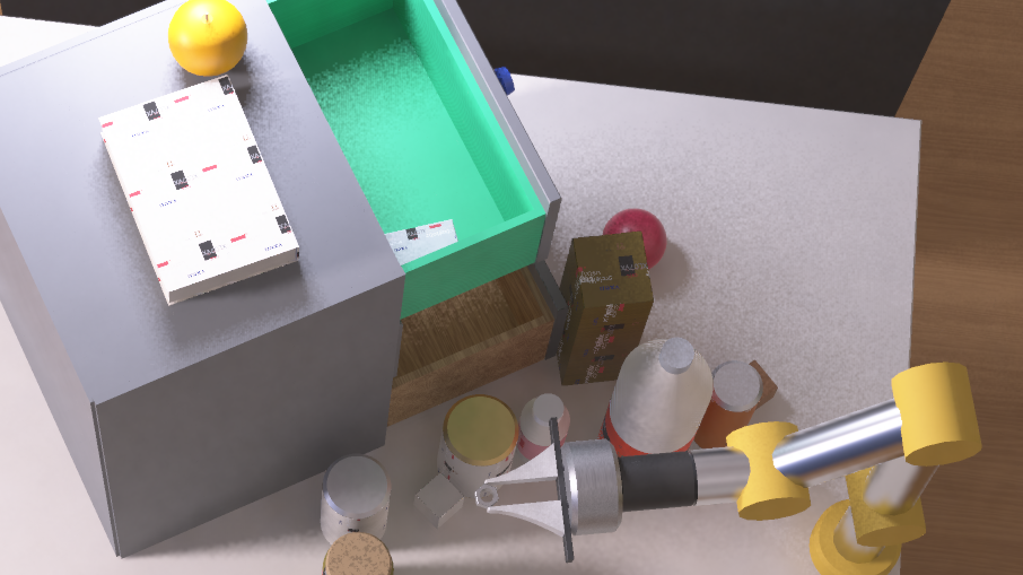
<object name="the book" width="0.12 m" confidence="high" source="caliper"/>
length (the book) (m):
0.18
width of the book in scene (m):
0.12
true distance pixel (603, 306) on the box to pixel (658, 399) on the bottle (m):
0.13
